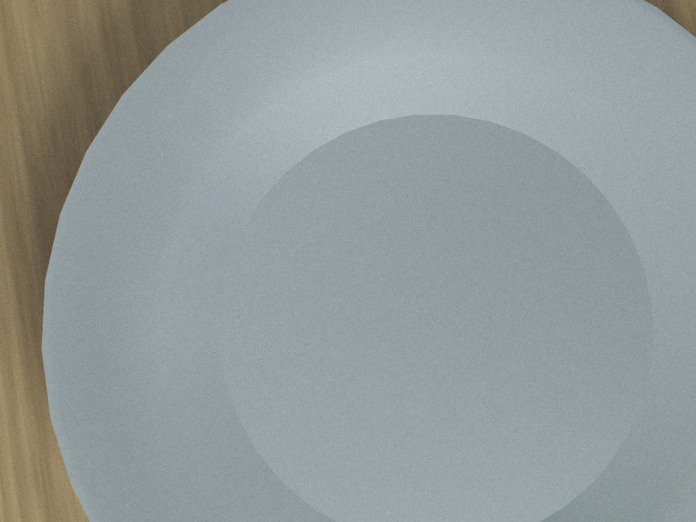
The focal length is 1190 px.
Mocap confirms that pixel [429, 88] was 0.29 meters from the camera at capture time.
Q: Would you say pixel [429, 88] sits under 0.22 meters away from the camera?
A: No.
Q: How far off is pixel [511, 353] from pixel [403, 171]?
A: 0.051 meters
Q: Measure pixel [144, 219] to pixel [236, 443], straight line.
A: 0.057 meters
